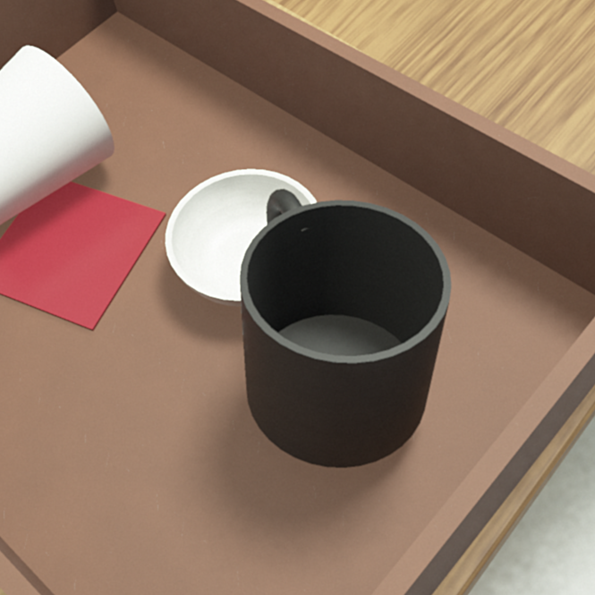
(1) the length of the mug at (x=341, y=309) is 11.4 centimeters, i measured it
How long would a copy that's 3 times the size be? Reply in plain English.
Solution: Going by the figure you gave, it's 34.2 centimeters.
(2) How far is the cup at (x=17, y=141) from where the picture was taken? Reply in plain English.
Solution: It's 46.3 centimeters away.
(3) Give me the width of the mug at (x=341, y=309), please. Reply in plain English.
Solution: 7.9 centimeters
